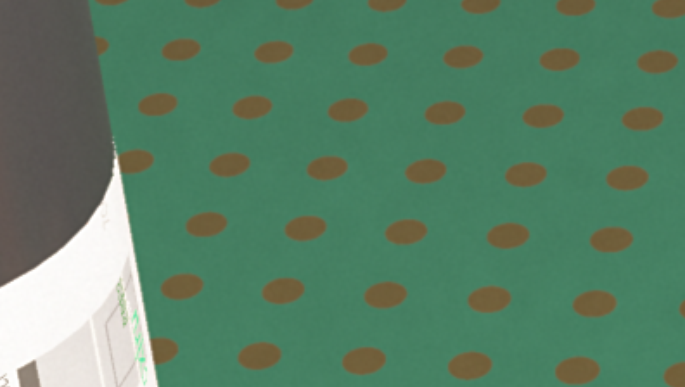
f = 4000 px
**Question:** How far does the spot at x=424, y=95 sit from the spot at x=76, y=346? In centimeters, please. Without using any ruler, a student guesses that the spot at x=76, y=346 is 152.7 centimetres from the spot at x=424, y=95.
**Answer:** Roughly 146.2 centimetres in a straight line.

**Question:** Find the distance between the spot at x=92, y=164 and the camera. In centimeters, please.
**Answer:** That's 73.3 centimetres.

